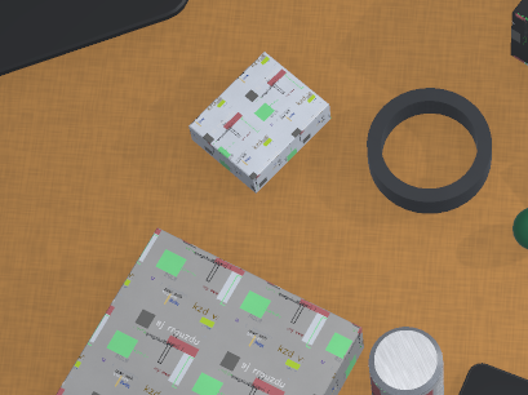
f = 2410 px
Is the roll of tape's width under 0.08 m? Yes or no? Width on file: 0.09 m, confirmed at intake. no
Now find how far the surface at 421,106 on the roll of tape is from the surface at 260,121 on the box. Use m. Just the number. 0.12
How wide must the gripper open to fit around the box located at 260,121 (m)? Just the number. 0.08
